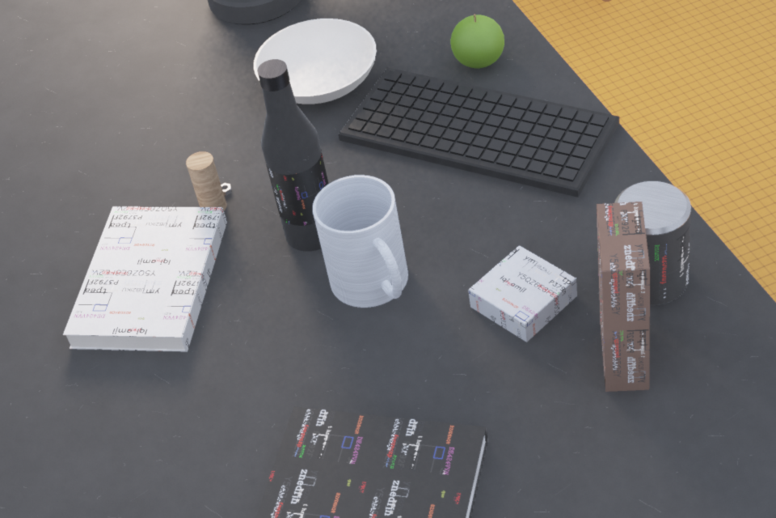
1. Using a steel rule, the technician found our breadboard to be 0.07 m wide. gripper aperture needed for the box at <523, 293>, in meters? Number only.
0.08
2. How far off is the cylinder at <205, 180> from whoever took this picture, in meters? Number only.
1.53
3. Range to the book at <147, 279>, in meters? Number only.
1.48
